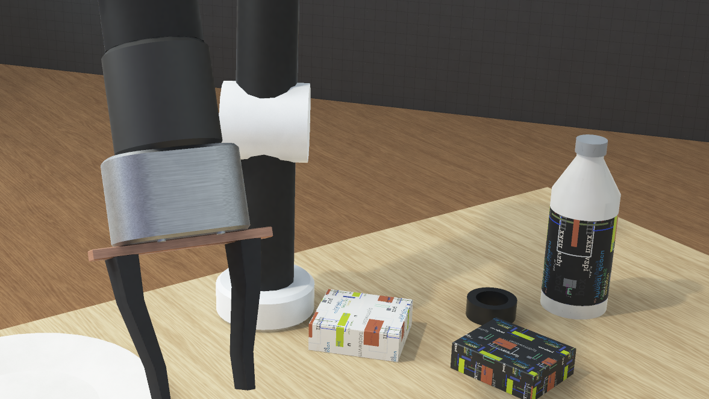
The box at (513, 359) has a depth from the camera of 101.6 cm.
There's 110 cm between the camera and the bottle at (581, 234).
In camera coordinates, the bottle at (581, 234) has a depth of 110 cm.
